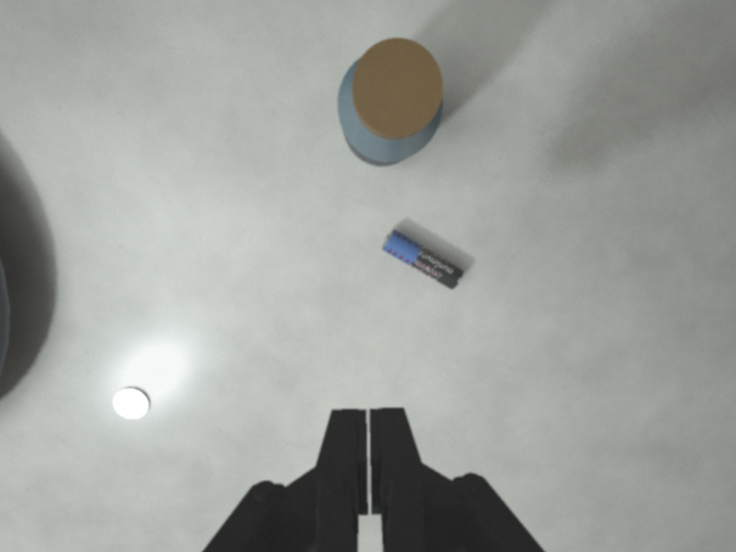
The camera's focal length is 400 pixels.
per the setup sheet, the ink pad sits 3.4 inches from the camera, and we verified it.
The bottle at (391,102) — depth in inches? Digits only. 5.1
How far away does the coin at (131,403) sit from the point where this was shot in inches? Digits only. 10.3
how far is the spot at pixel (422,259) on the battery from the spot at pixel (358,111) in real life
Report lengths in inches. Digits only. 4.5
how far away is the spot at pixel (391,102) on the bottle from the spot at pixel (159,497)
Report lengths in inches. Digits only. 11.8
